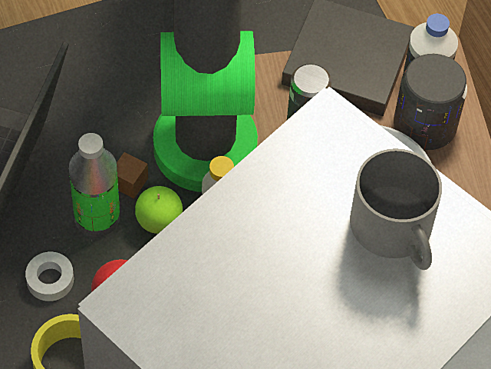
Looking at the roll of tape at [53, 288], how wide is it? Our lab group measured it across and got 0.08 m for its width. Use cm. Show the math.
Actual size ≈ 8.0 cm (given)
So the width is 8.0 cm.
